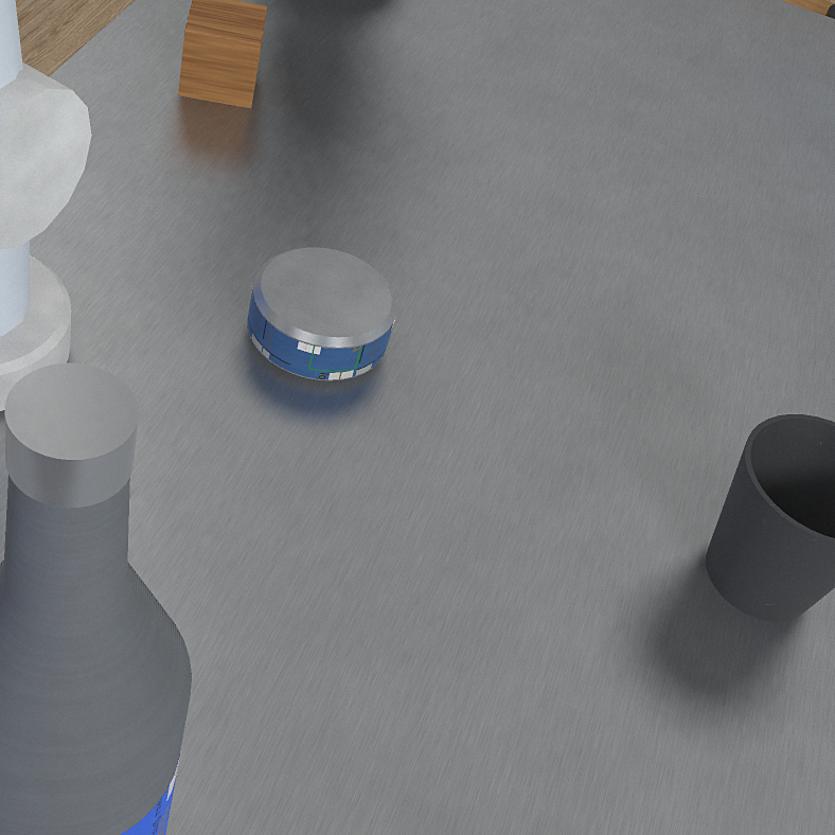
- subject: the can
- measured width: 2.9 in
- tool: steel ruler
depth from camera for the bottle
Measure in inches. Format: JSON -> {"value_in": 11.6}
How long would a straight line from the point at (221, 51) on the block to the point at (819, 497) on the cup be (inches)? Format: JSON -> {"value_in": 17.2}
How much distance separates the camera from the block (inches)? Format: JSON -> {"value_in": 31.1}
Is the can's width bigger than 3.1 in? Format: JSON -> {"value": false}
